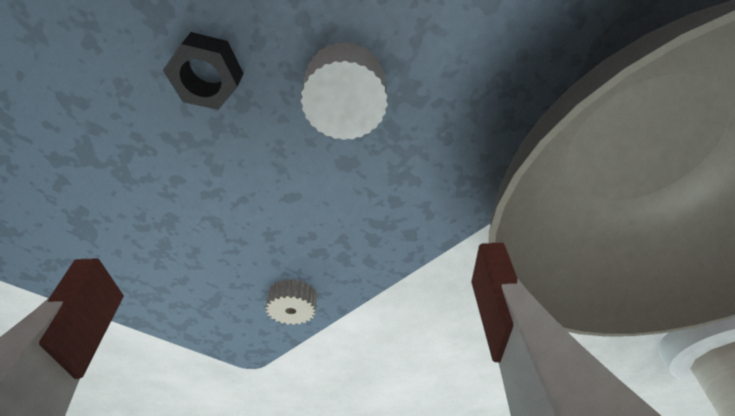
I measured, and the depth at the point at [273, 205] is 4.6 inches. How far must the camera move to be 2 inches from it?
2.6 inches
